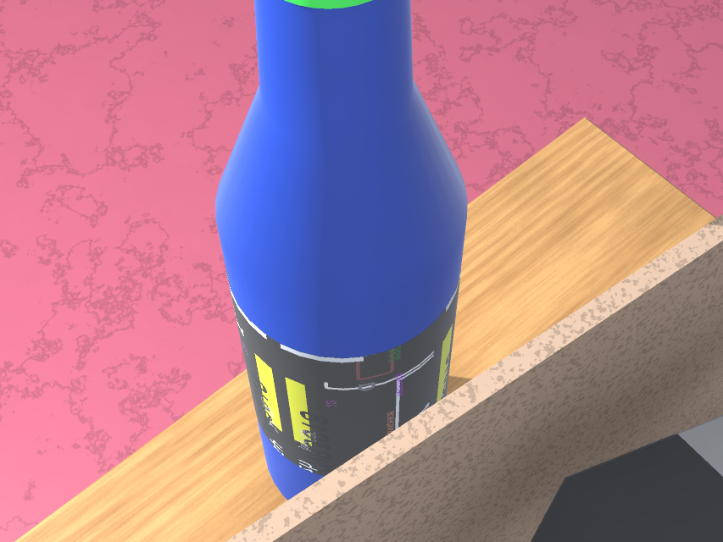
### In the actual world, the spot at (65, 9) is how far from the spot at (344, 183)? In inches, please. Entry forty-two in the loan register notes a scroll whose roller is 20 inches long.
67.8

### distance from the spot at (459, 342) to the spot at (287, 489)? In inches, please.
3.4

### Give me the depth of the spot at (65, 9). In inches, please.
72

